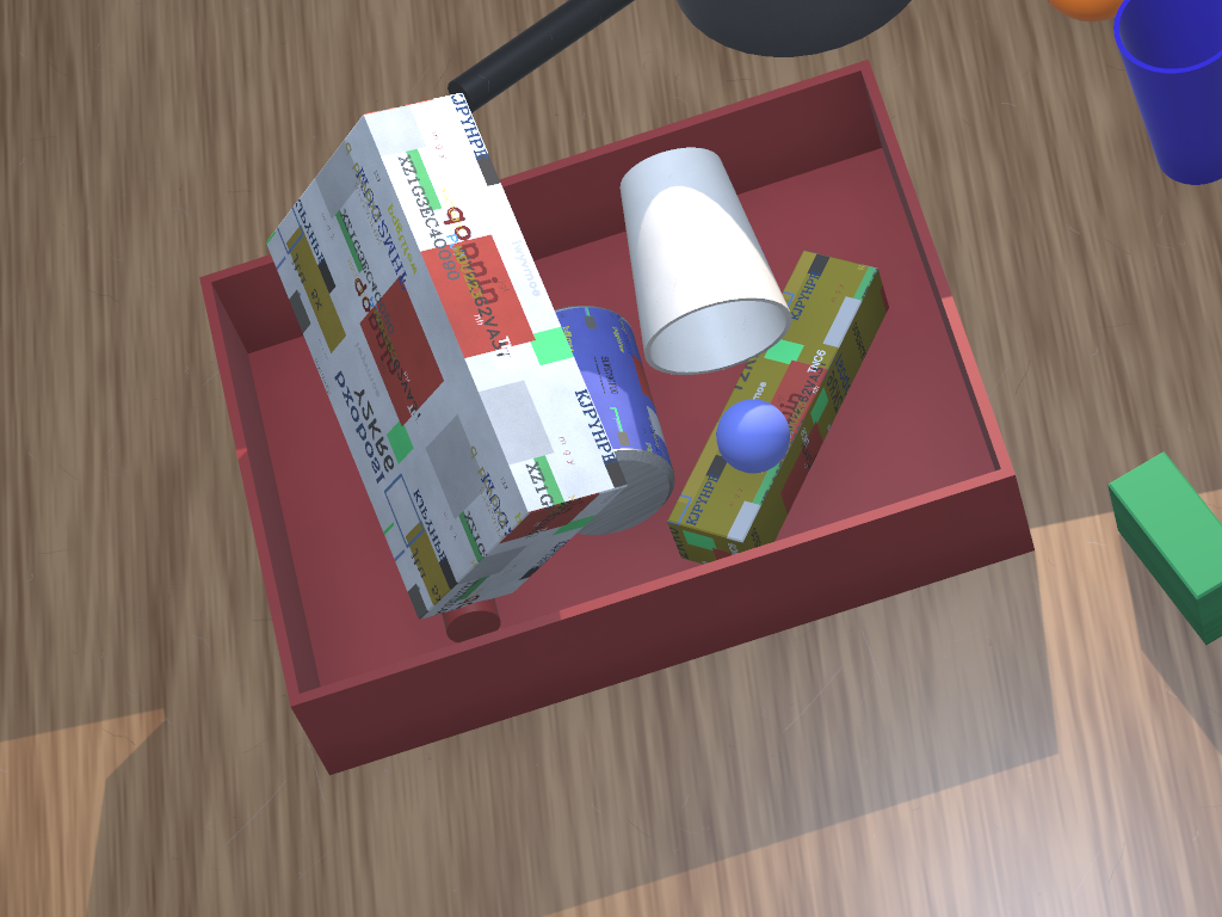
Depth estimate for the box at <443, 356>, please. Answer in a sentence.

The camera is separated from the box at <443, 356> by 2.1 m.

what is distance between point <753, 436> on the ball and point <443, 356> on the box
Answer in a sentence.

Taking depth into account, point <753, 436> on the ball and point <443, 356> on the box are 0.19 m apart.

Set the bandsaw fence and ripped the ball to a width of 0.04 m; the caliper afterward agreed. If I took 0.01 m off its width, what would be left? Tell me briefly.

Going by the figure you gave, it's 0.03 m.

